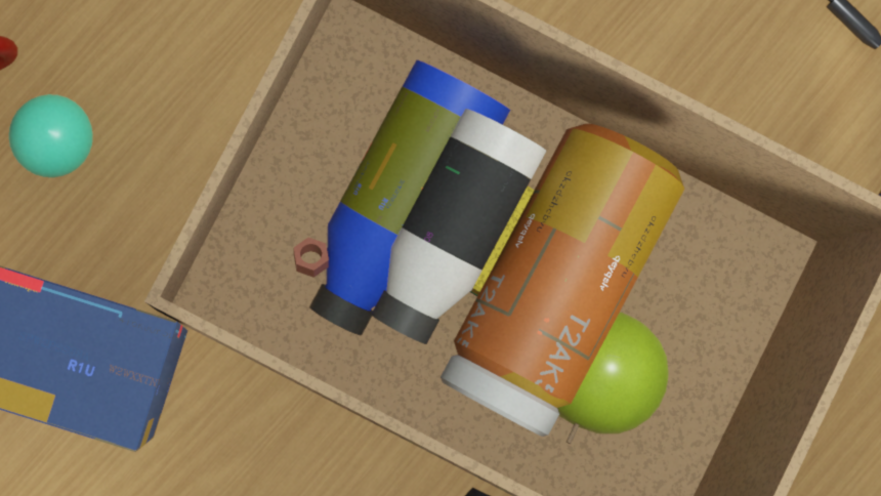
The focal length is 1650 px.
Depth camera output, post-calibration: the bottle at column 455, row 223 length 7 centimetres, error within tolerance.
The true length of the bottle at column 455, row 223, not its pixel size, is 7 centimetres.
